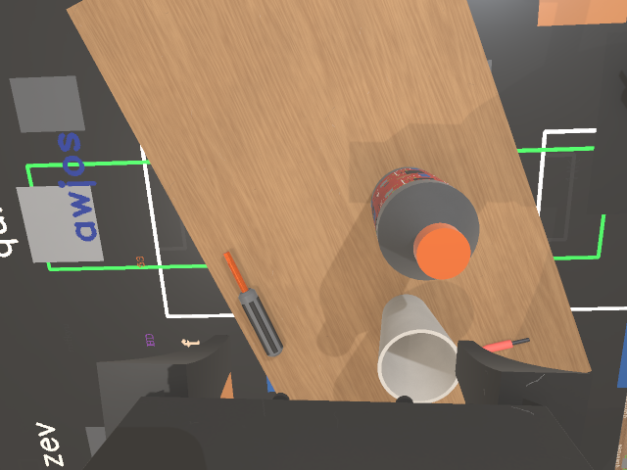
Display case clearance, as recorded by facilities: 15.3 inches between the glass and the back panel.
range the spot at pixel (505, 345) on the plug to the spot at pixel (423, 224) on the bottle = 9.1 inches
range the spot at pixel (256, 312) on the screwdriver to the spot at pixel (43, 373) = 9.9 inches
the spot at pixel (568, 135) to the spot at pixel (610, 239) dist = 4.3 inches
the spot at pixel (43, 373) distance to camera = 18.3 inches
